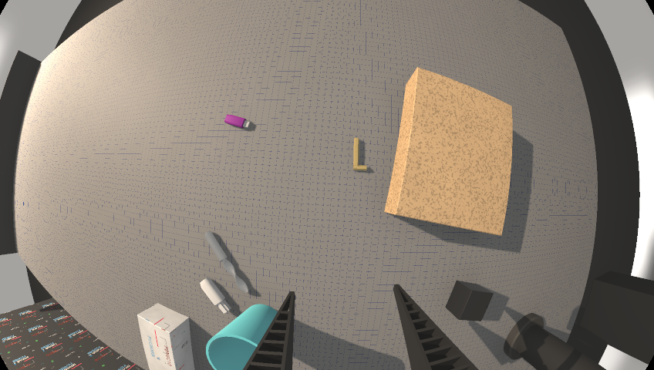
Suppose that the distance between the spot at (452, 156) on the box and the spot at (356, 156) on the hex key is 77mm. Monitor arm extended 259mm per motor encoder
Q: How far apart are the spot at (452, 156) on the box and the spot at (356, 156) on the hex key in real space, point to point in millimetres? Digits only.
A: 77
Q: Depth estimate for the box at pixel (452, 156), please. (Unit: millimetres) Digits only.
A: 154
